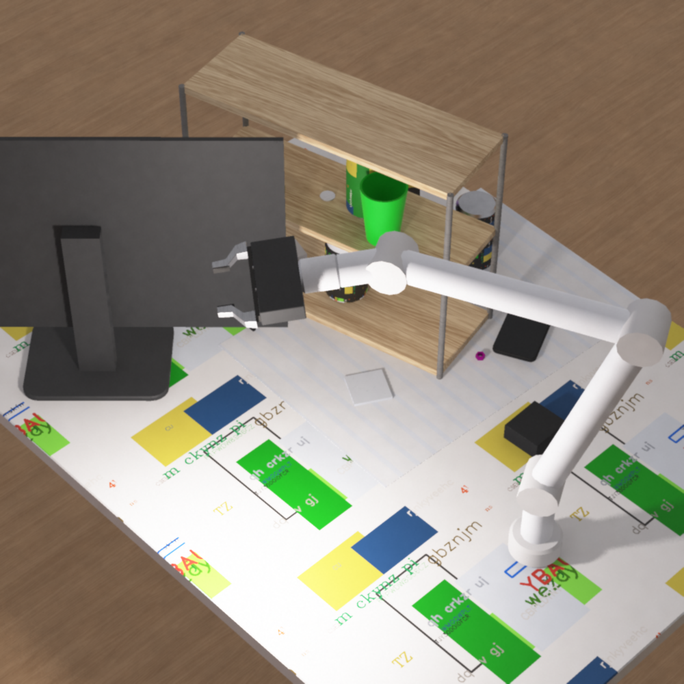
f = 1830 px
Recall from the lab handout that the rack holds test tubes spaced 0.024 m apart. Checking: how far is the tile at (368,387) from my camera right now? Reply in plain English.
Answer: Somewhere near 2.76 m.
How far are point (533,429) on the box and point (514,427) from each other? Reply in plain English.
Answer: Just about 0.03 m.
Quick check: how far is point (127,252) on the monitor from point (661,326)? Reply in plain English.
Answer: About 0.83 m, straight-line.
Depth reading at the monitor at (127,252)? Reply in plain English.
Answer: It's 2.64 m away.
